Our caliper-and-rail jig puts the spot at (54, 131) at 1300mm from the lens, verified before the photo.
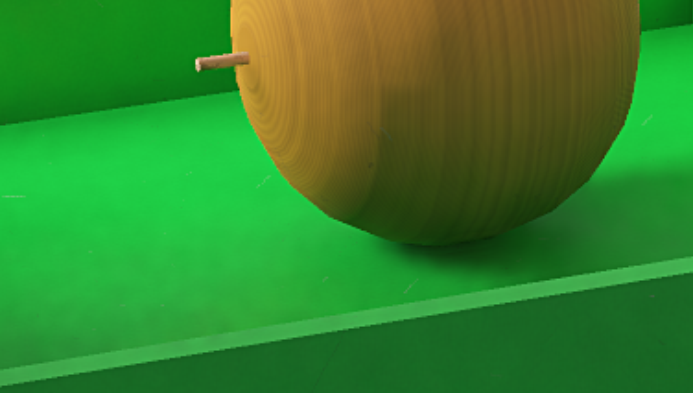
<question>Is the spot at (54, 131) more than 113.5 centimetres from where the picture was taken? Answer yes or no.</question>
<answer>yes</answer>
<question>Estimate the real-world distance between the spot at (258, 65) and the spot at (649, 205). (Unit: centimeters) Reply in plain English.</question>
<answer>It comes to 11.8 centimetres.</answer>
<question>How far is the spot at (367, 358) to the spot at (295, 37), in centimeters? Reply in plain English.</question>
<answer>I get 32.6 centimetres.</answer>
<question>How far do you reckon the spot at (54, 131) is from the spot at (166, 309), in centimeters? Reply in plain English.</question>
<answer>17.7 centimetres</answer>
